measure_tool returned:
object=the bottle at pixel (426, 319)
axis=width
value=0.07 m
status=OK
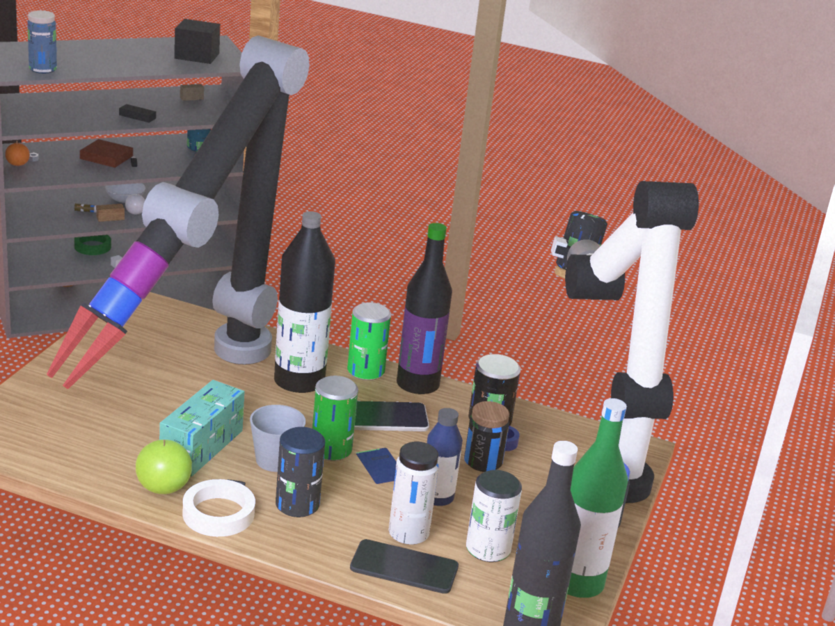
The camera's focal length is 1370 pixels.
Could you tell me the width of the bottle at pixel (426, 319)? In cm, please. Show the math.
True span = 7.0 cm, as given
Answer: 7.0 cm
